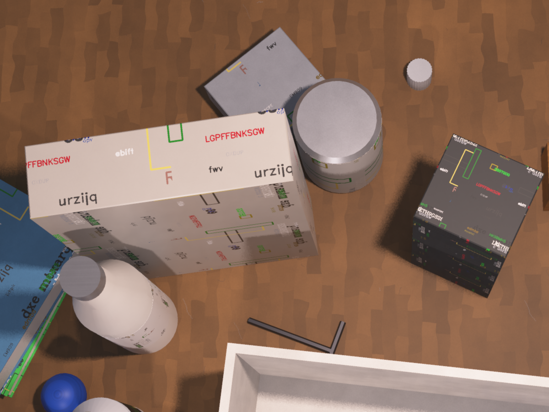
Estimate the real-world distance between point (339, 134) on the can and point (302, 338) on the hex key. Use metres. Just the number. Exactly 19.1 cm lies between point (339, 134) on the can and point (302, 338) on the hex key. 0.191
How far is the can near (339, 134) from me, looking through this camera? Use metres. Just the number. 1.007
